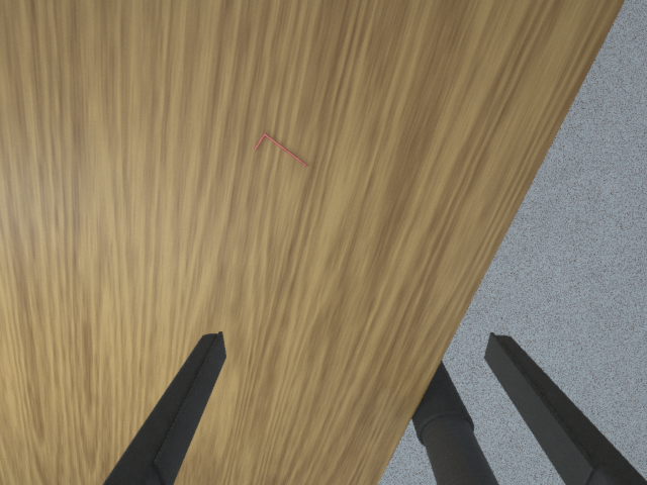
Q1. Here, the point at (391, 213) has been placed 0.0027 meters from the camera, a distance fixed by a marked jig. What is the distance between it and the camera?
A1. I think there's been a mix-up: it looks like 0.366 meters, not 0.0027 meters.

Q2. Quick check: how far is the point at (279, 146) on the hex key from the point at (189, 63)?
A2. My estimate is 0.116 meters.

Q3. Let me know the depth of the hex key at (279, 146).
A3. Somewhere near 0.332 meters.

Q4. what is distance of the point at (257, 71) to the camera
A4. Maybe 0.308 meters.

